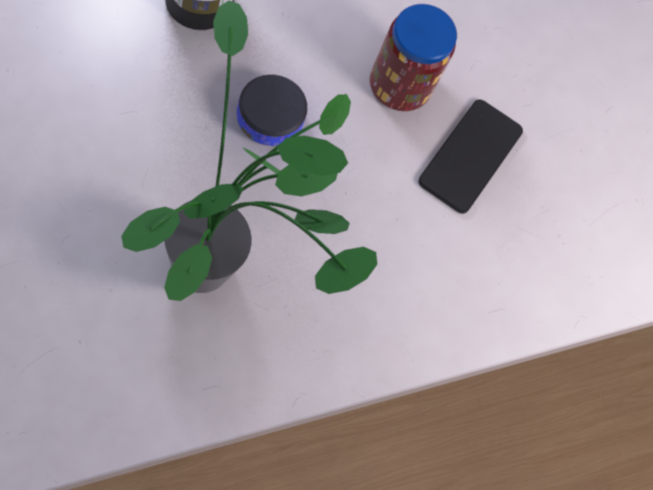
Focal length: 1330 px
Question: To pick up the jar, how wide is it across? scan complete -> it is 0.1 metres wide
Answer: 0.1 metres

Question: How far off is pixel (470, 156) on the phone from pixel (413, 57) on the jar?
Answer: 0.21 metres

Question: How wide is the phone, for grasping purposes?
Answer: 0.09 metres

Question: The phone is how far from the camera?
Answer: 2.08 metres

